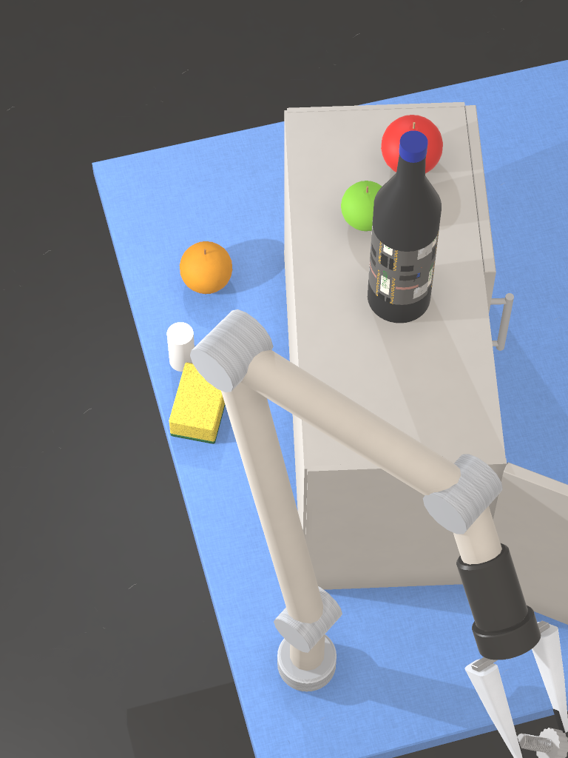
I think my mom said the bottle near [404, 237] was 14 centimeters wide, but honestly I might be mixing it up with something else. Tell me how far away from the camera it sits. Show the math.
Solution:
Real span ≈ 7.5 cm
Endpoints: (372, 224), (438, 229)
Span in the image = √((438 − 372)² + (229 − 224)²) = 66 px
Focal length ≈ 1900 px
Distance = focal length × real span ÷ span in the image = 1900 × 7.5 ÷ 66 = 215.9 cm
